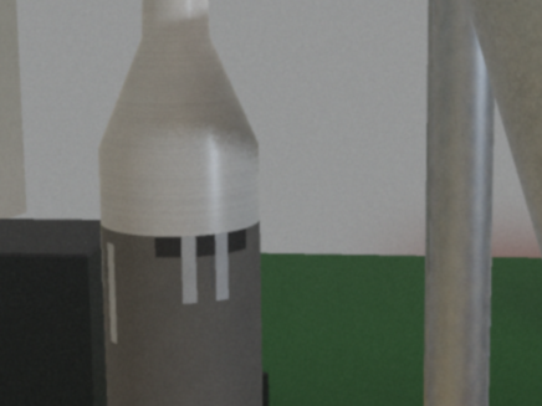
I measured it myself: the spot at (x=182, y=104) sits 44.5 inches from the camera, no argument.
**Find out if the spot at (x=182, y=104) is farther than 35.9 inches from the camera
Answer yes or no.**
Yes

